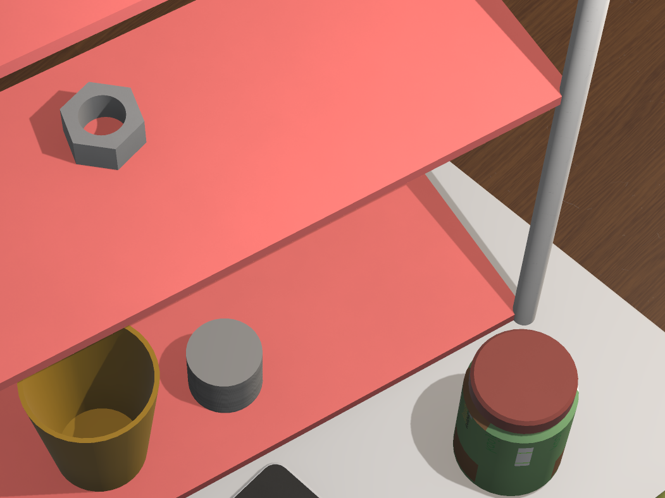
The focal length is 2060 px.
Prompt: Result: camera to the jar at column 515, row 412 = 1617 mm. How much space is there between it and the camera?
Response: 1617 mm

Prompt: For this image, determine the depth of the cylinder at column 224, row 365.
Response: 1720 mm

